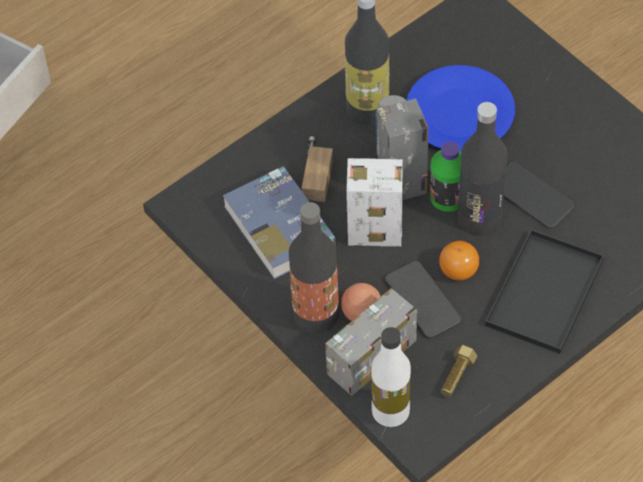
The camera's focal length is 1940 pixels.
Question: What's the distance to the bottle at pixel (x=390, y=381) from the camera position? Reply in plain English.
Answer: Maybe 3 m.

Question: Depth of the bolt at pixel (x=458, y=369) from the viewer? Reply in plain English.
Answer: It's about 3.14 m away.

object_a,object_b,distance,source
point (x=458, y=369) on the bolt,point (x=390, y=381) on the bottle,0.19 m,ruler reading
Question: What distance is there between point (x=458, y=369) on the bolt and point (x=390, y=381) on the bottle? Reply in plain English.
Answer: According to the information above, 0.19 m.

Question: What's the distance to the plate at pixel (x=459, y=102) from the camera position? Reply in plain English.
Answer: 3.56 m.

